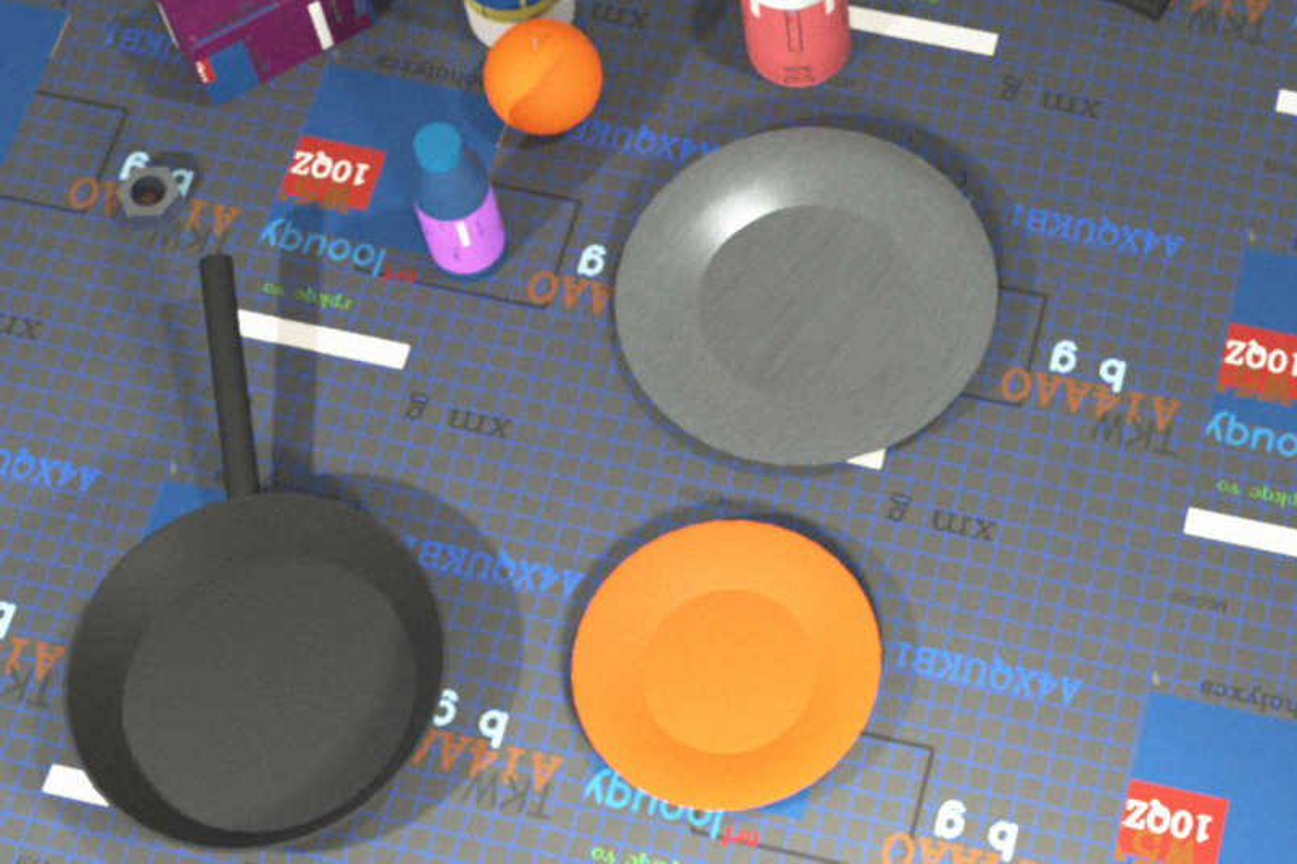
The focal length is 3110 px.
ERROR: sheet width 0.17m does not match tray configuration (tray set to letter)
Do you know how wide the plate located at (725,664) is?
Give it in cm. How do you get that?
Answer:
Distance from the camera ≈ 198.5 cm
Opposite edges: (574, 665), (878, 665)
Size in the image = 878 − 574 = 304 px
Physical size = distance from the camera × size in the image / focal length = 198.5 × 304 / 3110 = 19.4 cm
